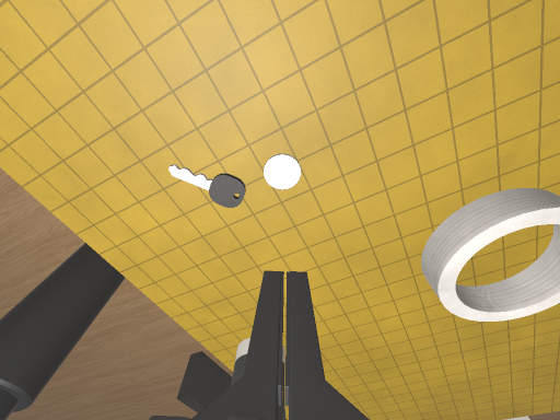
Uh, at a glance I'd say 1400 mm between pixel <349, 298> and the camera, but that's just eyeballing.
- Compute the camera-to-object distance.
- ~206 mm
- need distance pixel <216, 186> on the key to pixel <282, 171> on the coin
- ~42 mm
